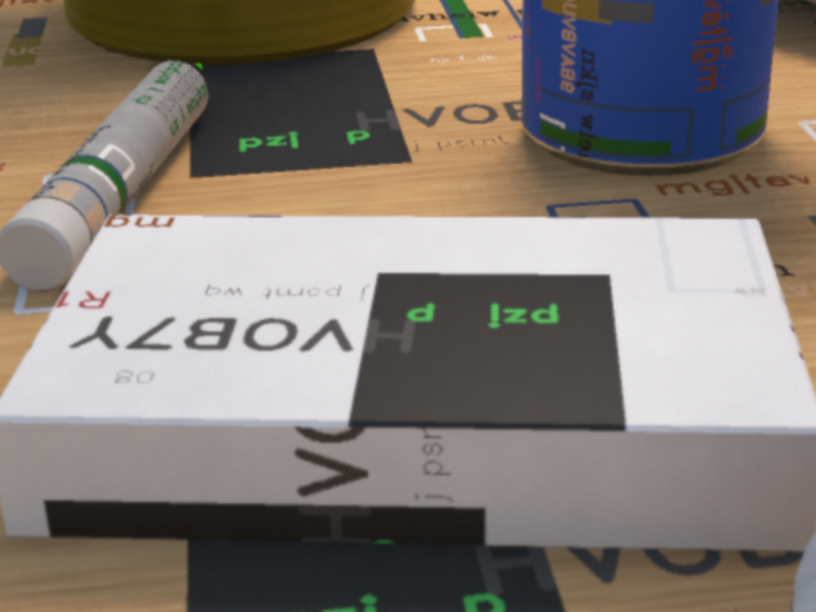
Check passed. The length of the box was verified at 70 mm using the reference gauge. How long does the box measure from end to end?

70 mm

